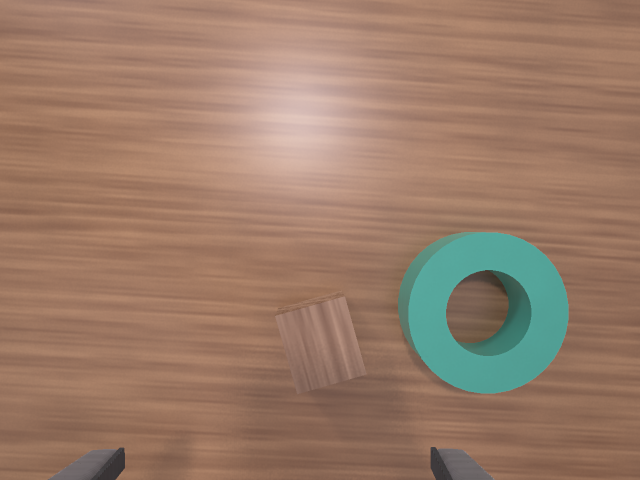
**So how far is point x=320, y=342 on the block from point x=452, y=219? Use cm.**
7

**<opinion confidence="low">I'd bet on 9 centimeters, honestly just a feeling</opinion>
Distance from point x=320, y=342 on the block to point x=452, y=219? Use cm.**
7

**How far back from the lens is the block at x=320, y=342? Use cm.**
17

